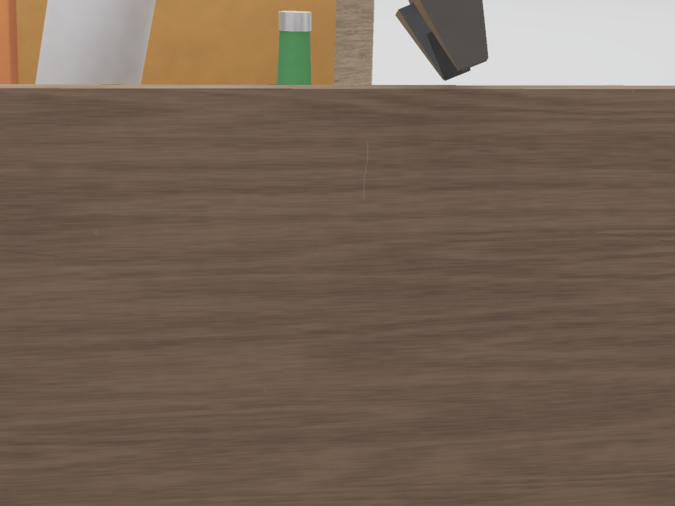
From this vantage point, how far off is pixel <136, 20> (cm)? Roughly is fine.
About 81cm.
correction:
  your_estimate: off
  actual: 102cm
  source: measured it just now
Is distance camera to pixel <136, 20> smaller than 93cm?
no
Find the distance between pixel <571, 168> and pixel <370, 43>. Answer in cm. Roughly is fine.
752cm
